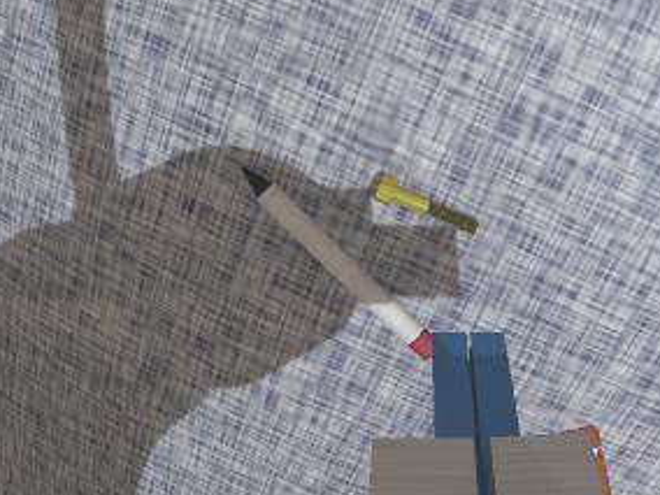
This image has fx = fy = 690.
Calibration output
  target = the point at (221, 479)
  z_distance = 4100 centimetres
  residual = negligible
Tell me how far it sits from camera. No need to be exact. That 4100 centimetres doesn't fit this picture. I'd estimate 32 centimetres.
